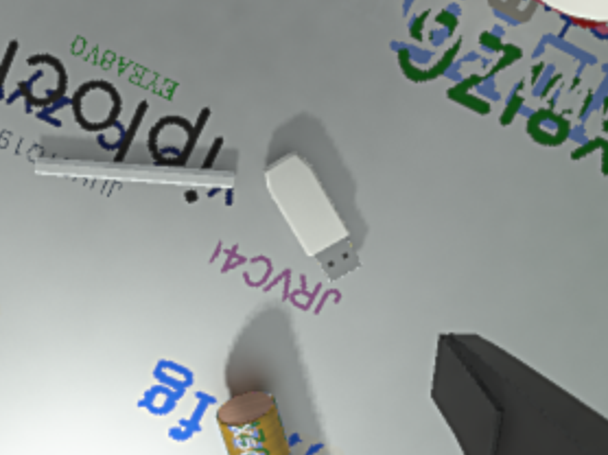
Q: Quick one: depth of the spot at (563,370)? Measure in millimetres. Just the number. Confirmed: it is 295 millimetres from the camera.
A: 295
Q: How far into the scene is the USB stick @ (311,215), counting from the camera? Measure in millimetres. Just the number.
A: 257
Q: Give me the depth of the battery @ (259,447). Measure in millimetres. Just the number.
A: 263
